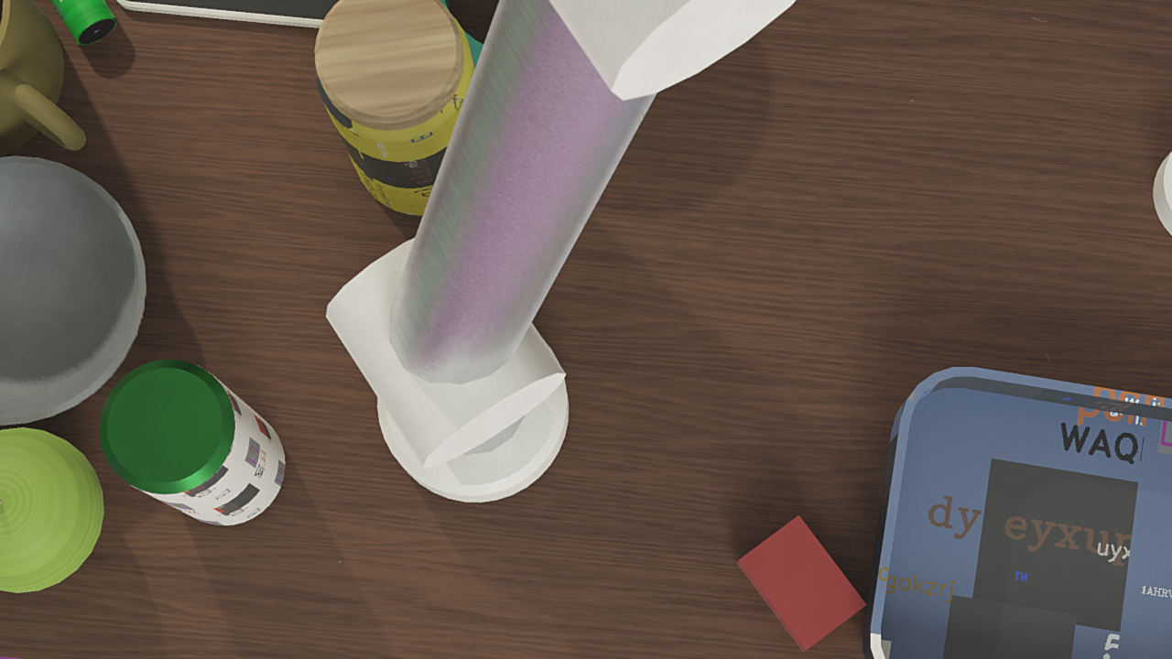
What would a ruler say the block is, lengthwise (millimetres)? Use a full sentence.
The span of the block along its longest direction is 48mm.
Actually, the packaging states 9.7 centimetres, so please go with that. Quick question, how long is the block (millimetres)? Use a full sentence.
Along its longest axis, the block measures 97mm.
